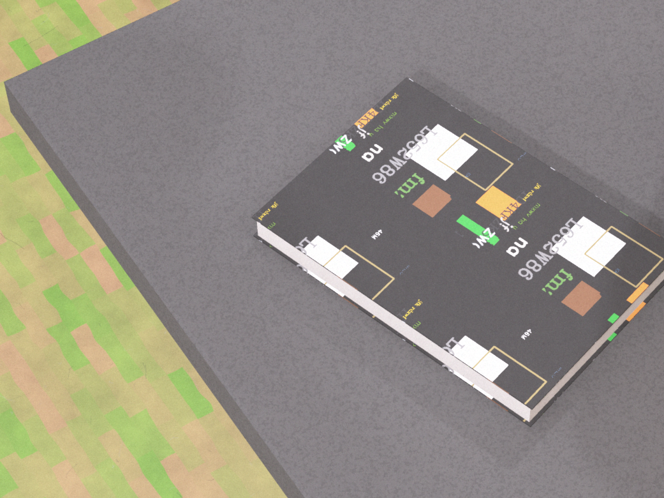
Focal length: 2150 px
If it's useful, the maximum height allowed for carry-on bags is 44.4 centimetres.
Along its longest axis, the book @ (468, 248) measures 18.4 centimetres.
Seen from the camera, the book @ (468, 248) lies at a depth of 110.3 centimetres.
